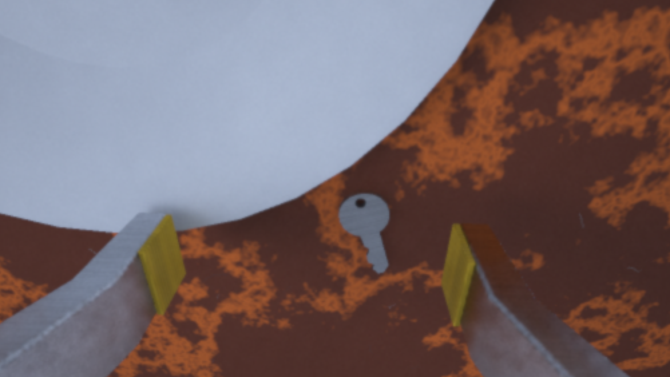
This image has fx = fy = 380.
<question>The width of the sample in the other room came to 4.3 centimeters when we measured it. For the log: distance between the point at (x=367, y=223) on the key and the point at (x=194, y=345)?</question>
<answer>10.4 centimeters</answer>
